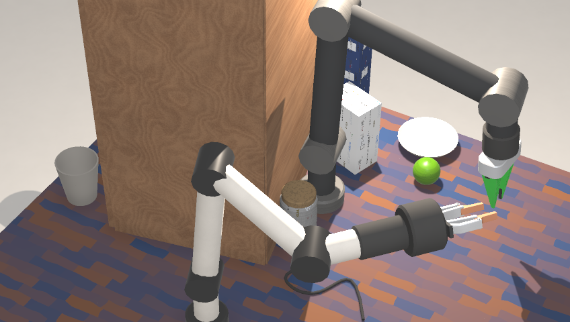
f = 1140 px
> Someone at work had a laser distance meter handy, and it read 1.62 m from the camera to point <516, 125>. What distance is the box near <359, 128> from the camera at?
The box near <359, 128> is at a depth of 1.84 m.
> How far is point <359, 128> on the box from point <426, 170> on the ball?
The distance from point <359, 128> on the box to point <426, 170> on the ball is 0.13 m.
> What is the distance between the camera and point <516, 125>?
The distance from the camera to point <516, 125> is 1.62 m.
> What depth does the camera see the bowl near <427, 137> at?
The bowl near <427, 137> is at a depth of 1.98 m.
